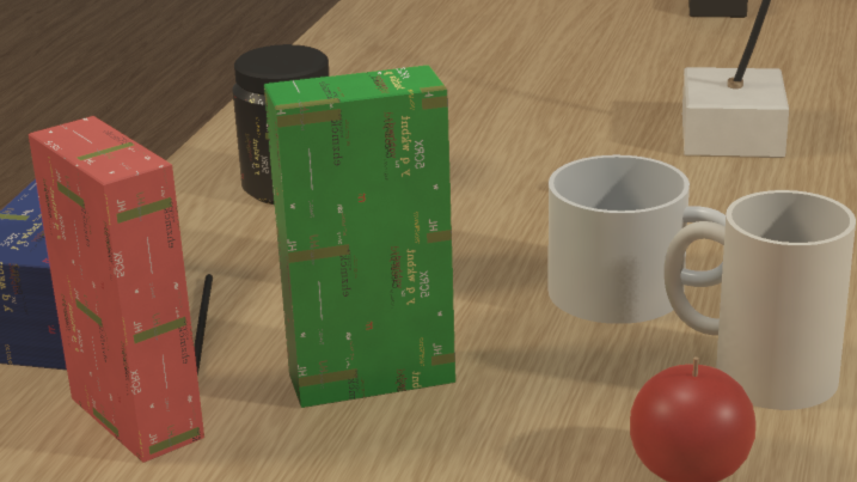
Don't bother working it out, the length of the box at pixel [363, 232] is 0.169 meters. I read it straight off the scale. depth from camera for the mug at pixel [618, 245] The camera is separated from the mug at pixel [618, 245] by 0.883 meters.
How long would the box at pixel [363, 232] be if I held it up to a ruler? The overall length of the box at pixel [363, 232] works out to 0.169 meters.
